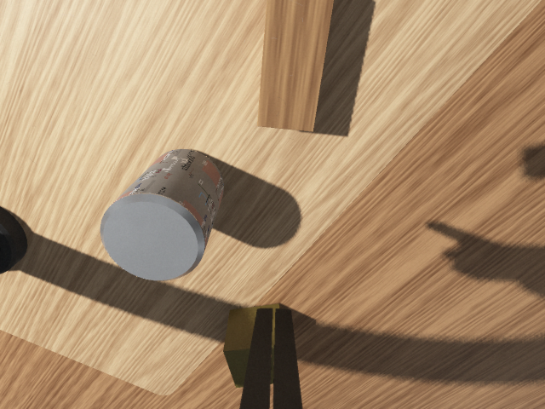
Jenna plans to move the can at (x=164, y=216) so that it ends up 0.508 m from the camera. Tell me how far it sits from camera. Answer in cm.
The range from the camera to the can at (x=164, y=216) is 21.5 centimetres.
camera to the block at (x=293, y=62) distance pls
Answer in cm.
The z-distance from the camera to the block at (x=293, y=62) is 22.6 centimetres.
